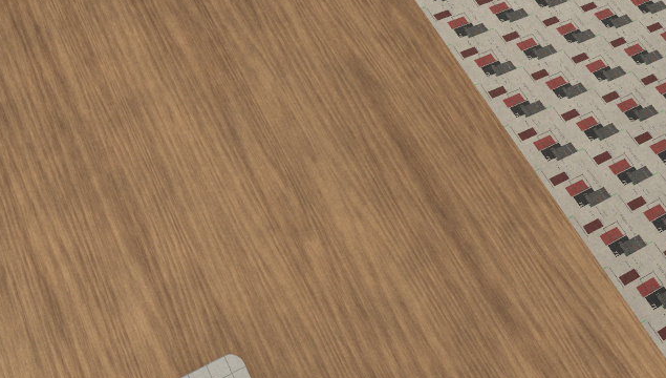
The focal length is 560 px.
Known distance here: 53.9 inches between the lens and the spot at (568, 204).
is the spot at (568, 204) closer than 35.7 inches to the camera No
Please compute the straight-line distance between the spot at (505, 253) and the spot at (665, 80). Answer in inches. 55.8 inches
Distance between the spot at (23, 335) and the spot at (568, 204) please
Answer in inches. 49.5 inches
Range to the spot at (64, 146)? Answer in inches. 19 inches
